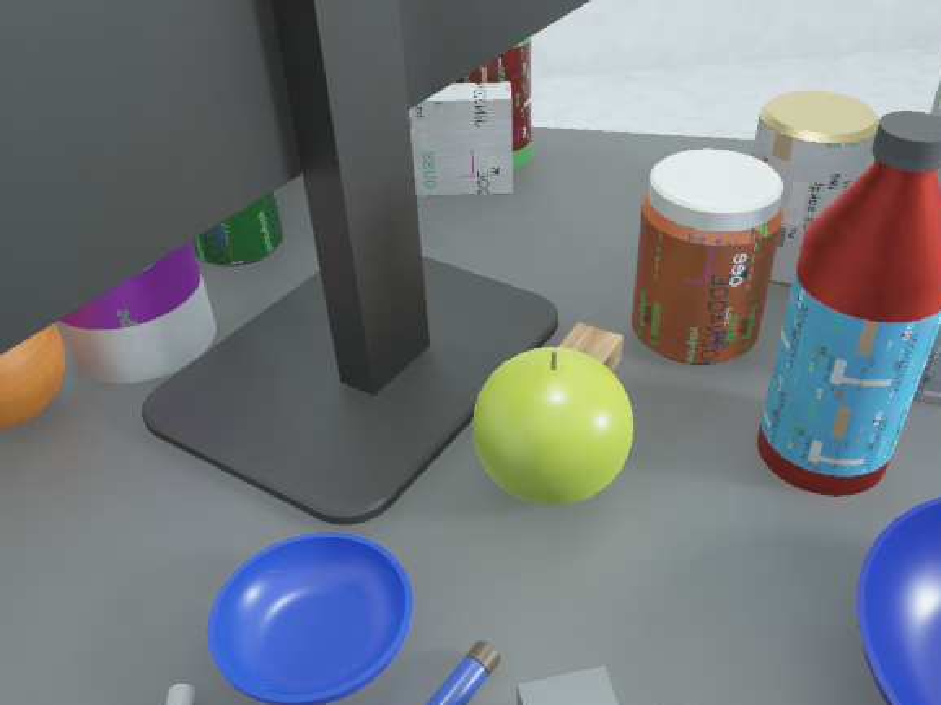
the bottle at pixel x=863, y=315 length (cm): 19
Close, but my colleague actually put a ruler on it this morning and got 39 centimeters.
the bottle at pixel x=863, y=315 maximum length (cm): 39
